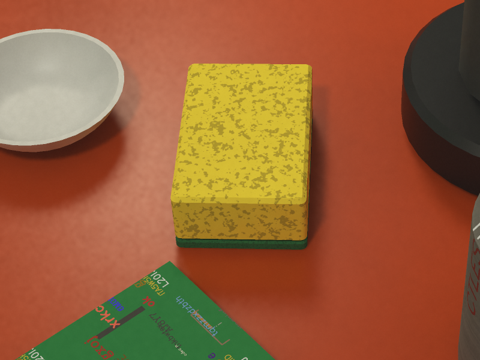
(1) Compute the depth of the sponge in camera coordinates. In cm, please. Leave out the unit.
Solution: 67.7
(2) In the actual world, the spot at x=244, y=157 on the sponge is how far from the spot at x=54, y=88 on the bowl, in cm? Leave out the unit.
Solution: 14.5
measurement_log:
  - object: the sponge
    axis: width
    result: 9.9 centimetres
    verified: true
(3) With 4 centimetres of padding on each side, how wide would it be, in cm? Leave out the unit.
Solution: 17.9
